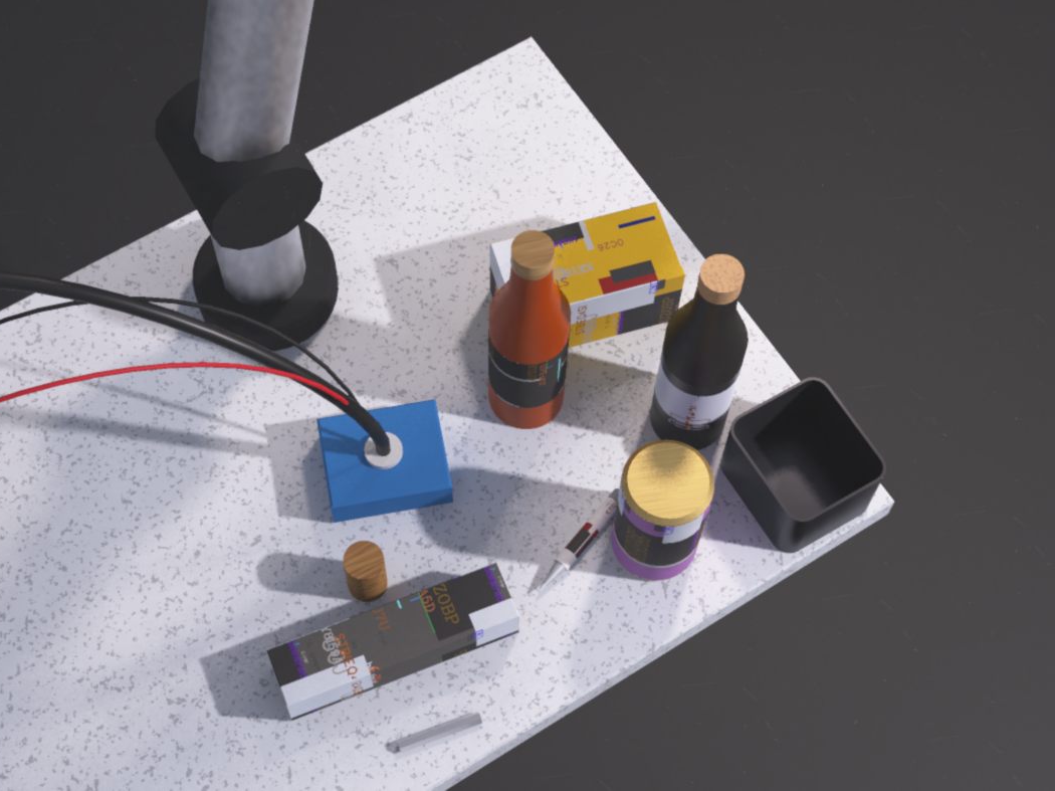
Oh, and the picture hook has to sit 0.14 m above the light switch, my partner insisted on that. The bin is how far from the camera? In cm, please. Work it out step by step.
Real span ≈ 10.3 cm
Edge pixels: (745, 503), (857, 425)
Span in the image = √((857 - 745)² + (503 - 425)²) = 136 px
Focal length ≈ 1790 px
Depth = focal length · real span / span in the image = 1790 · 10.3 / 136 = 135.6 cm
